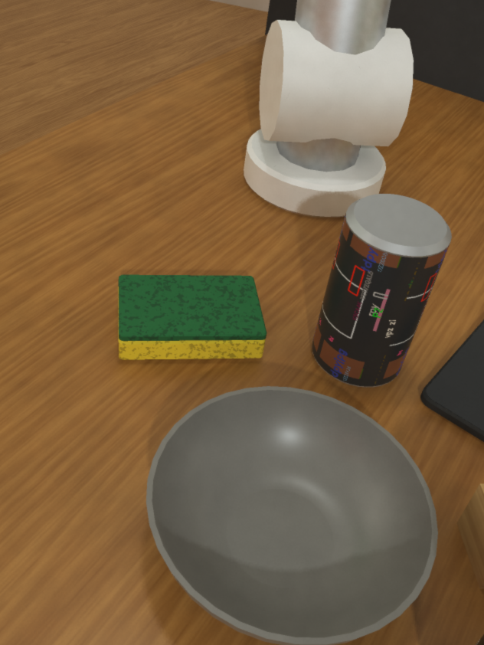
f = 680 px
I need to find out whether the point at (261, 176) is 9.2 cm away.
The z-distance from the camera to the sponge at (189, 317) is 47.8 cm.
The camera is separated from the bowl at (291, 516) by 39.6 cm.
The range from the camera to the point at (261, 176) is 63.6 cm.
